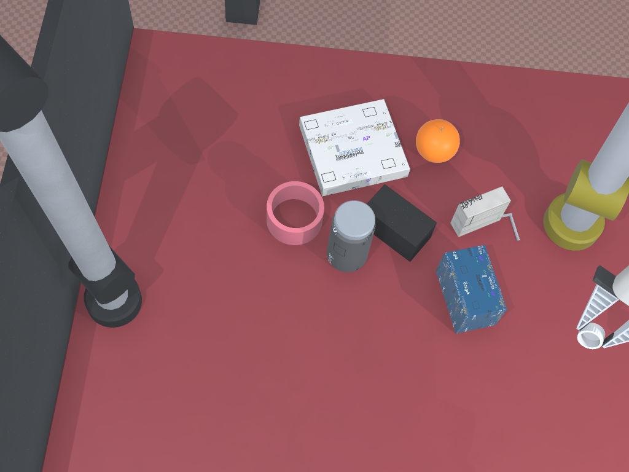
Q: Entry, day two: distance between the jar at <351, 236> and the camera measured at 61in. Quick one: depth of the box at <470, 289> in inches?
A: 63
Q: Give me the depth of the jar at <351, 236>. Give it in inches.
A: 61
